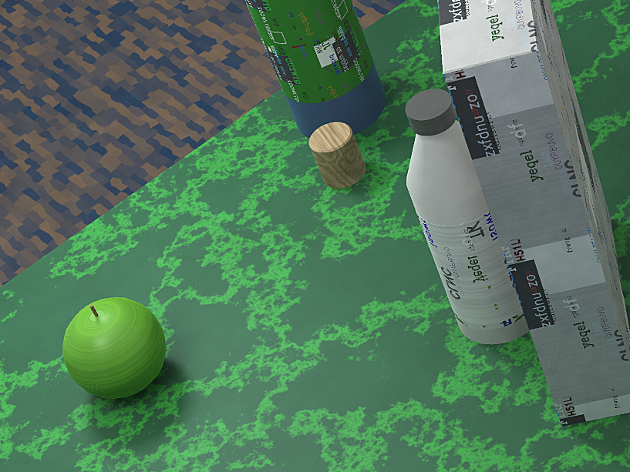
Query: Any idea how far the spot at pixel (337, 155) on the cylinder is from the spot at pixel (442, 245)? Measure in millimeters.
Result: 222mm
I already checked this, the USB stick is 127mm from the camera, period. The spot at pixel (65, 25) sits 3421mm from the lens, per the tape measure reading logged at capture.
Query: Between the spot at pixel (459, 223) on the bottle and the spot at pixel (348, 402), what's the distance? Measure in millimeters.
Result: 160mm
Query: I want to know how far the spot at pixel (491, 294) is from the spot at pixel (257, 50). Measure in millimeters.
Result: 1986mm
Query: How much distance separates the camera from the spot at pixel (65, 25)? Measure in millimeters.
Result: 3421mm
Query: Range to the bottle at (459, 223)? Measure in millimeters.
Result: 1192mm
